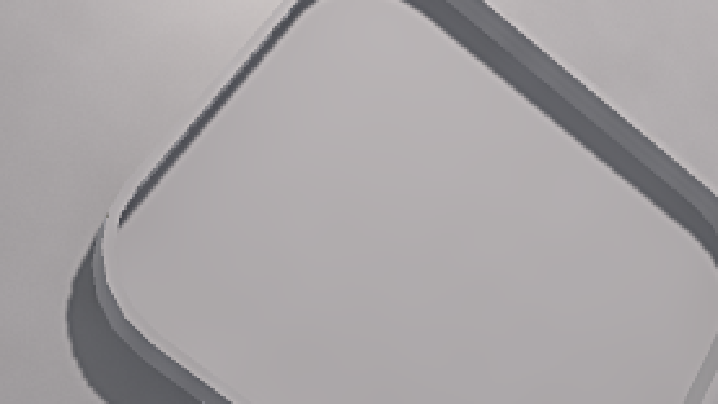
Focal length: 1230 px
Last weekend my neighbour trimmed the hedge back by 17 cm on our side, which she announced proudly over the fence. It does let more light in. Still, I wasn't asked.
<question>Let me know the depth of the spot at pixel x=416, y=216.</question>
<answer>Approximately 34.3 cm.</answer>
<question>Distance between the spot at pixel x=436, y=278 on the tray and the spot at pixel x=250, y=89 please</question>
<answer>Approximately 7.2 cm.</answer>
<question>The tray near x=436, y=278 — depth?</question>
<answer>Approximately 33.8 cm.</answer>
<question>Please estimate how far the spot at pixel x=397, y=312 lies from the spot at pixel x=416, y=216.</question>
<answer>Approximately 2.9 cm.</answer>
